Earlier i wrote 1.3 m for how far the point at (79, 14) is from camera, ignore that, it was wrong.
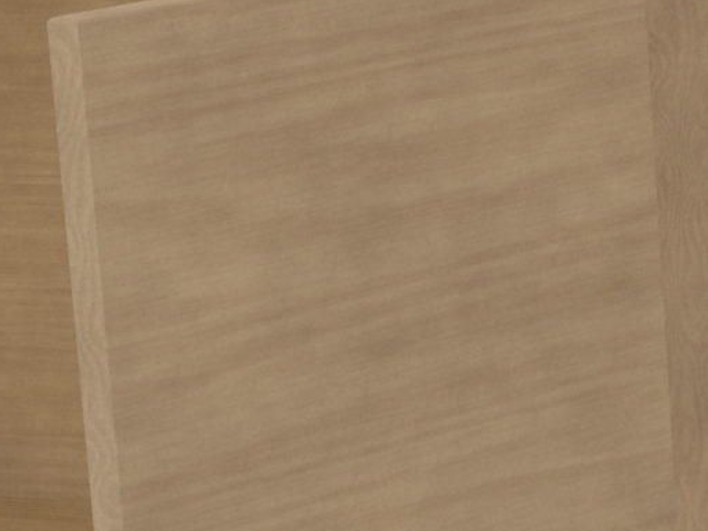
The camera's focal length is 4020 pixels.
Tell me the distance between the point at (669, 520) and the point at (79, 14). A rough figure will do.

0.27 m

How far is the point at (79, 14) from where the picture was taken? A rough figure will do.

1.09 m

